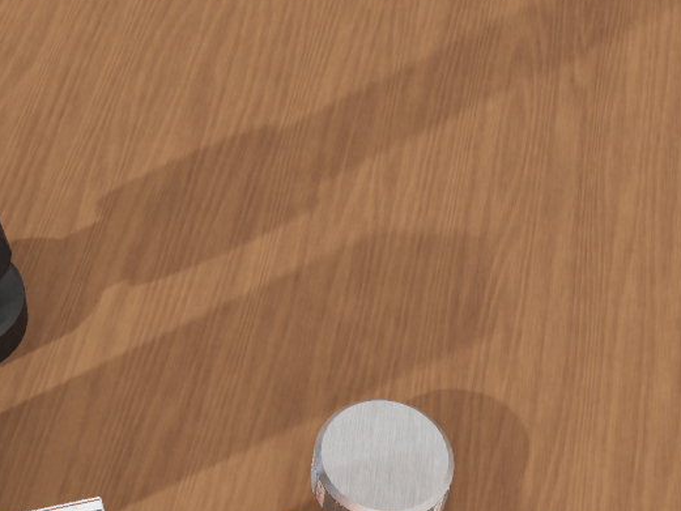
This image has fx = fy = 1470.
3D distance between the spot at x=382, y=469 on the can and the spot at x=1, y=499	23.3 cm
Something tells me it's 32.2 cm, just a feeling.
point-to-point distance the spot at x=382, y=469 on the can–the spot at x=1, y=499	23.3 cm
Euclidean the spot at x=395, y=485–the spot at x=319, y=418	8.6 cm
